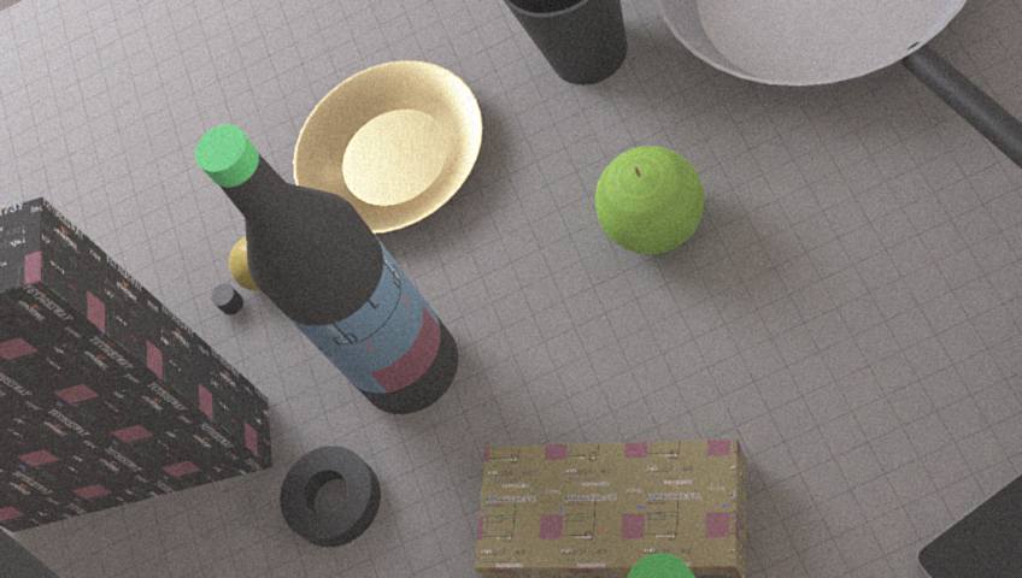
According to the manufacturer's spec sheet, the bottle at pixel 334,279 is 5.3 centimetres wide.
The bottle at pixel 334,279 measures 5.3 centimetres across.
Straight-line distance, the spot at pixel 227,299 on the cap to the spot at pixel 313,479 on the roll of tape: 12.1 centimetres.
